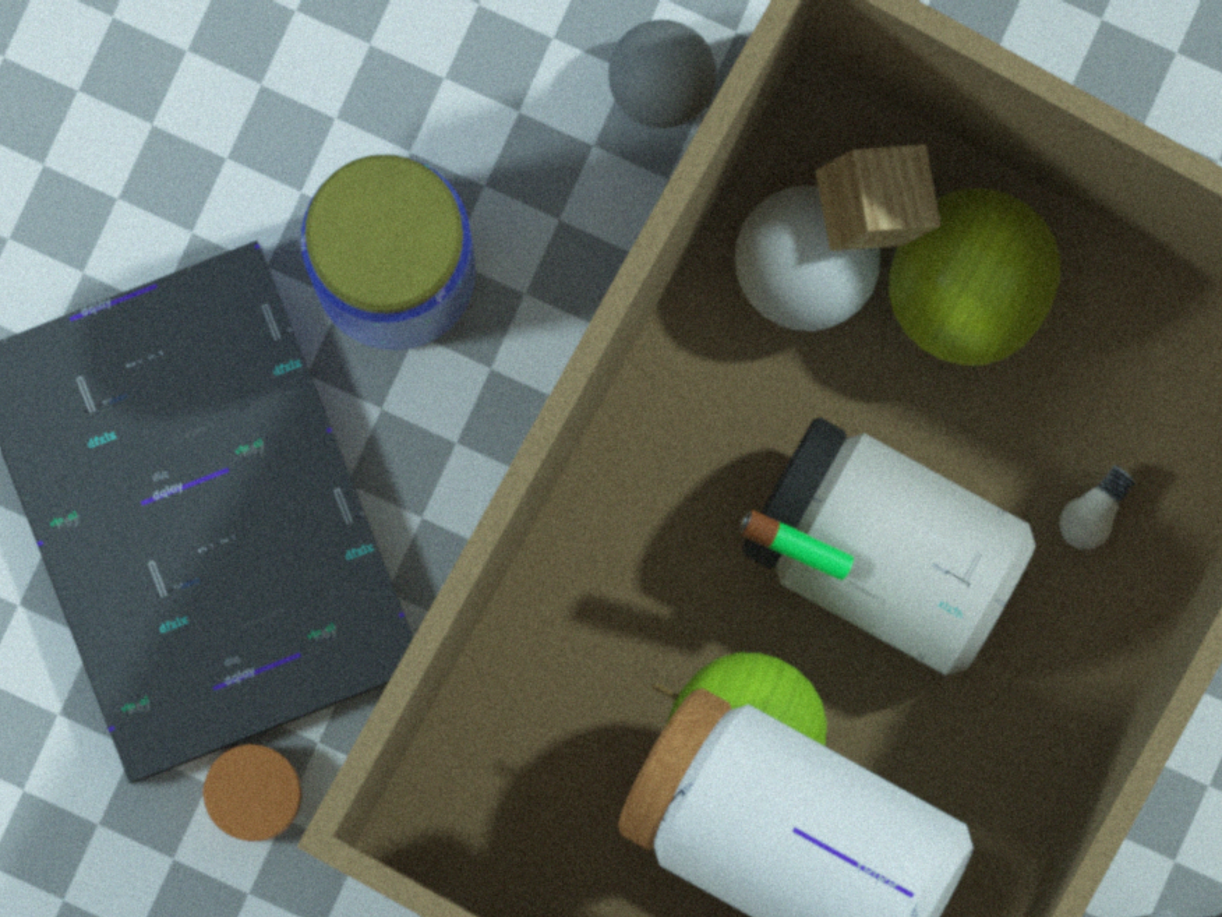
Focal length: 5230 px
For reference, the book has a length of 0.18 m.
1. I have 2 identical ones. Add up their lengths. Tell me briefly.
That would be 0.36 m.
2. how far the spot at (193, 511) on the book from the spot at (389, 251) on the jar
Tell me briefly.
Straight line: 0.16 m.
